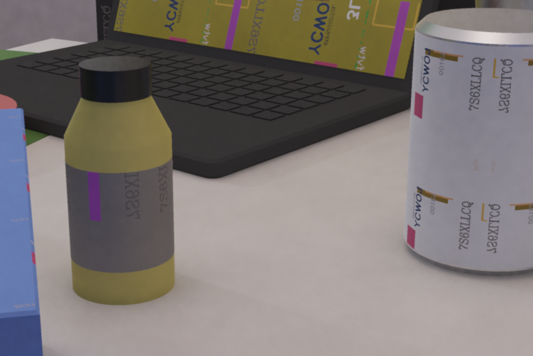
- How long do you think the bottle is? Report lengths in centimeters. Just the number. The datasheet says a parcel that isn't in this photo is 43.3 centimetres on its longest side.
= 10.5
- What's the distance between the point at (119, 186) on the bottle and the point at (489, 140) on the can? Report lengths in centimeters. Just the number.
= 15.9
